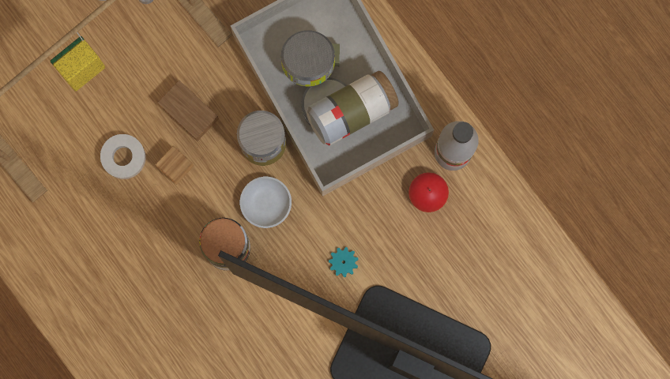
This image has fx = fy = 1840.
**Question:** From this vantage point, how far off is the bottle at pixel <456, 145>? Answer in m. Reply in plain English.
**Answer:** The scene depth at the bottle at pixel <456, 145> is 2.77 meters.

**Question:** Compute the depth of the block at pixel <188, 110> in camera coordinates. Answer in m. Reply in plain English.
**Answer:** The block at pixel <188, 110> has a depth from the camera of 2.93 meters.

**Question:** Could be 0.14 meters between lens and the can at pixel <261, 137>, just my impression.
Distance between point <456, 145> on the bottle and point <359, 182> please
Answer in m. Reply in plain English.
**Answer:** The straight-line distance between point <456, 145> on the bottle and point <359, 182> is 0.23 meters.

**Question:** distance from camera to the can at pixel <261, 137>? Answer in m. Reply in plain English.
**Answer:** The scene depth at the can at pixel <261, 137> is 2.84 meters.

